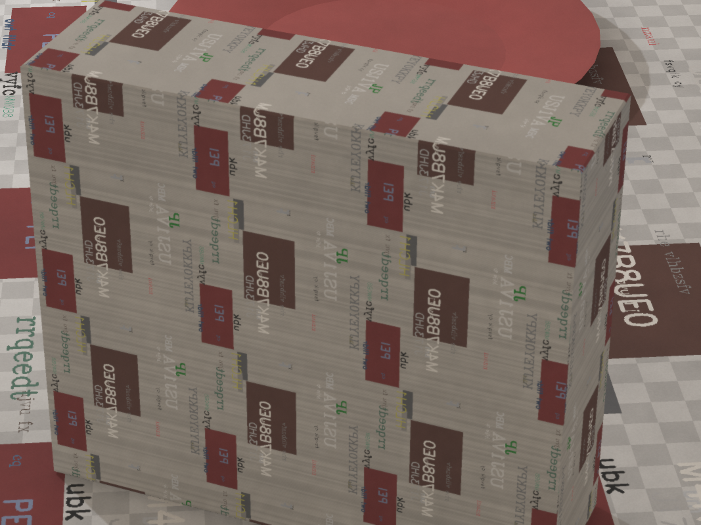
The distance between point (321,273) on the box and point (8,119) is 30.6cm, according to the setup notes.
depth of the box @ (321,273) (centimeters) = 56.4
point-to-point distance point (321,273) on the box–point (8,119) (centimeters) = 30.6
